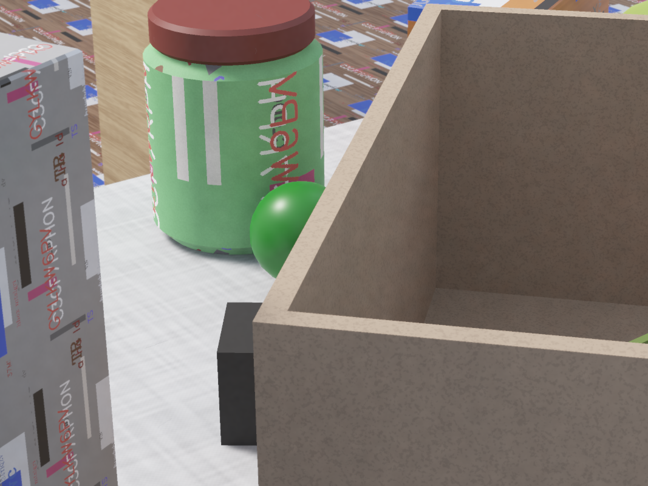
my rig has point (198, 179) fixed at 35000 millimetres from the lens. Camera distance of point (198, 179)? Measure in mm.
It looks closer to 656 millimetres, so I'd double-check that 35000 millimetres.
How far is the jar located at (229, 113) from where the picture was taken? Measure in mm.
641 millimetres.
